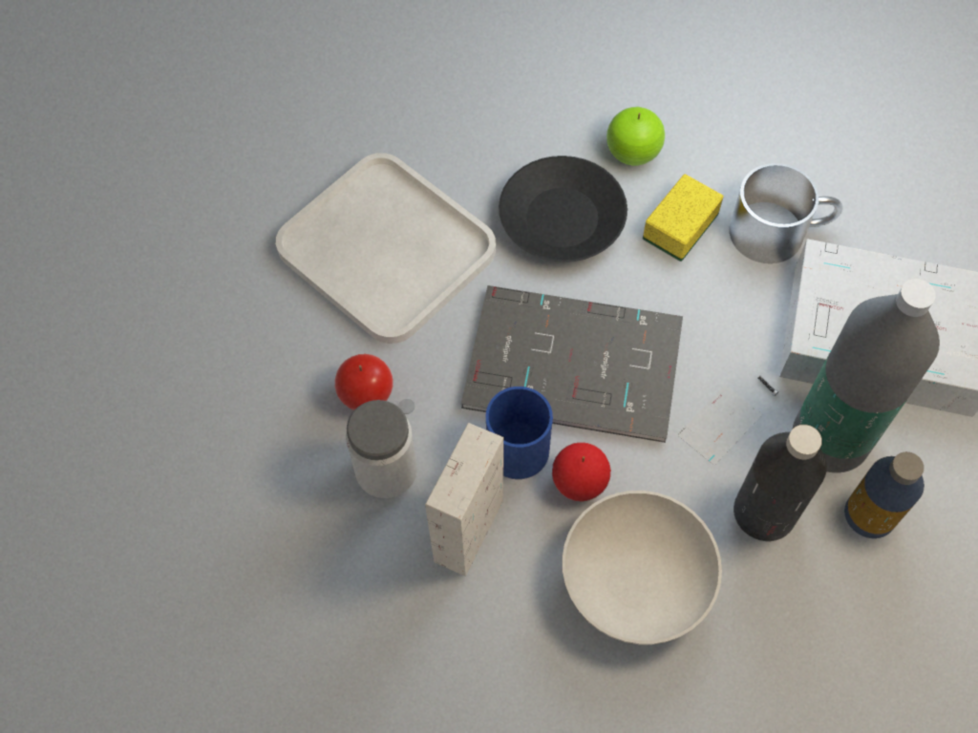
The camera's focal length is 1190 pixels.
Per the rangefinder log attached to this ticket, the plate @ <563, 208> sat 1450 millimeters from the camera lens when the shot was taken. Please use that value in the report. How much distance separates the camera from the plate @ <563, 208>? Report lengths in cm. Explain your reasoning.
Depth = 145.0 cm (as stated)
No estimate is needed, so the answer is 145.0 cm.
